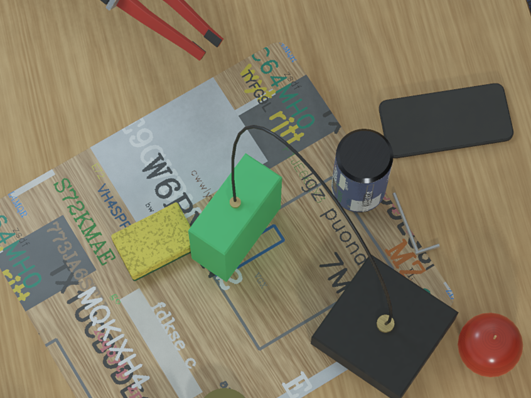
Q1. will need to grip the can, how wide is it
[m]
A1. 0.06

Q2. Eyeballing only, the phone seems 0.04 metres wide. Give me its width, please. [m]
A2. 0.08

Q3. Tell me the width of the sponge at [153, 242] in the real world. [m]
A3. 0.06

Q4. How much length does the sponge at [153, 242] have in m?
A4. 0.09

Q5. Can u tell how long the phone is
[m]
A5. 0.16

